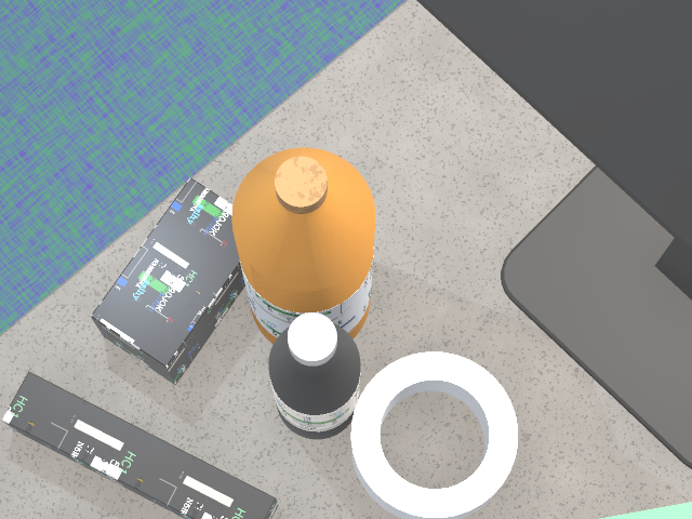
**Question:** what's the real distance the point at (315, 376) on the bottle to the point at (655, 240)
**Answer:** 32.7 centimeters

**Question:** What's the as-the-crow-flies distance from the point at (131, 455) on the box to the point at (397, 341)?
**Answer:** 21.2 centimeters

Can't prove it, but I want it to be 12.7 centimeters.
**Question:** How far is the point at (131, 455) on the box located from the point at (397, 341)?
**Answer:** 21.2 centimeters

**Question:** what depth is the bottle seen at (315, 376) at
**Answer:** 117.1 centimeters

